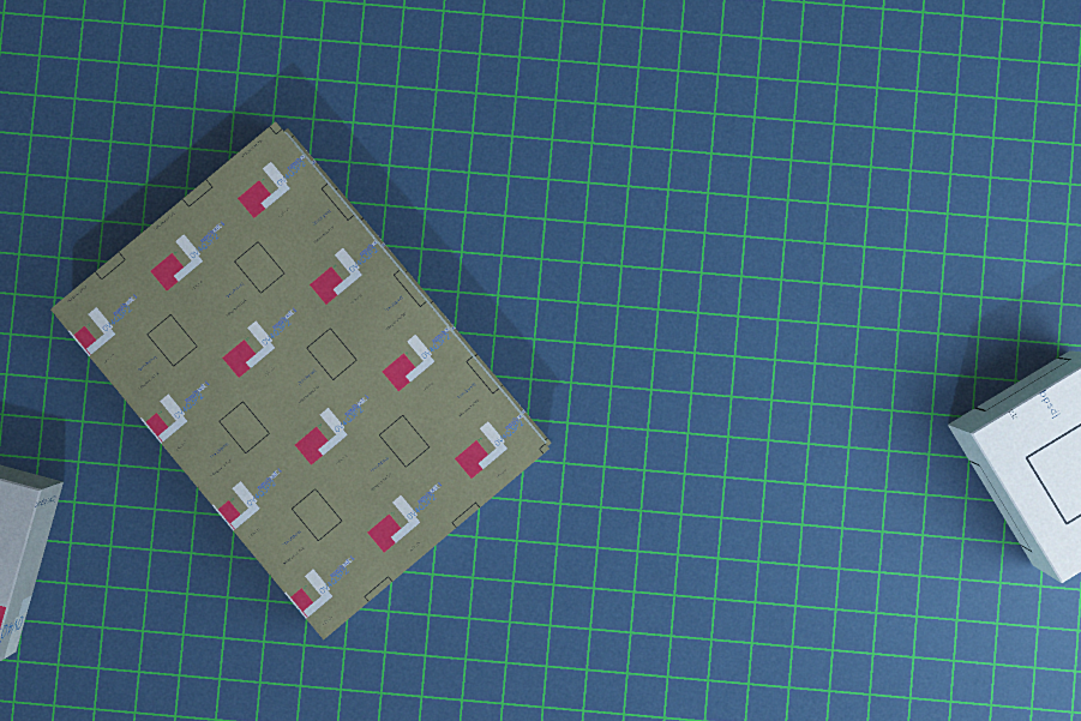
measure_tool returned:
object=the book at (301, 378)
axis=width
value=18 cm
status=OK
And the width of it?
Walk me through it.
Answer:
Real size = 18.0 cm (your figure)
Answer: 18.0 cm
